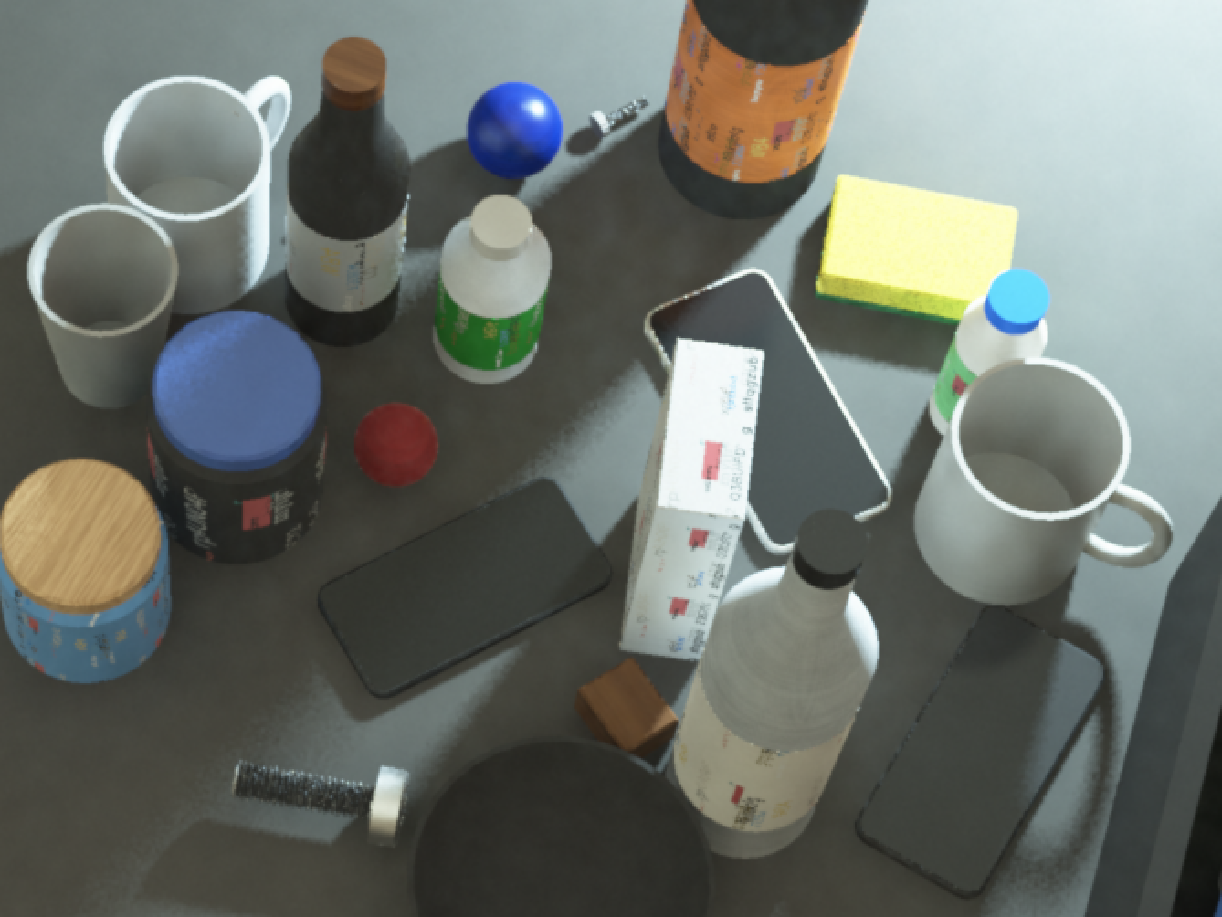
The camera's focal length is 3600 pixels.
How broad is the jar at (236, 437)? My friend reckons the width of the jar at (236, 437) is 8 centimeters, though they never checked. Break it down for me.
Depth ~ 173.8 cm
Edge pixels: (148, 437), (326, 437)
Size in the image = 326 - 148 = 178 px
True size = depth * size in the image / focal length = 173.8 * 178 / 3600 = 8.6 cm
